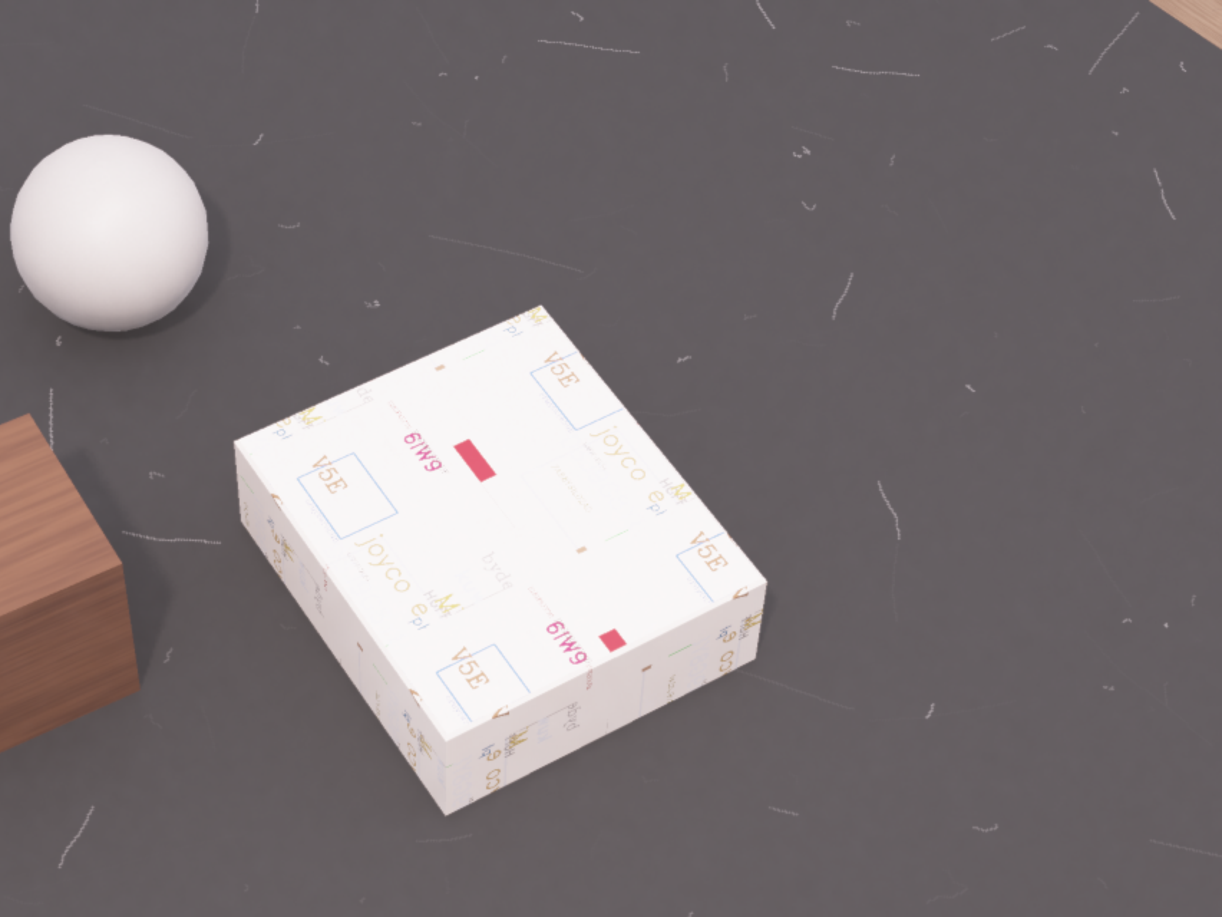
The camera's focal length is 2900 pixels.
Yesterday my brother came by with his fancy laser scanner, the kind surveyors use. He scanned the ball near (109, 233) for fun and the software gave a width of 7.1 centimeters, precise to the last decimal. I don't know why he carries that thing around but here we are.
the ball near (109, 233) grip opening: 7.1 centimeters
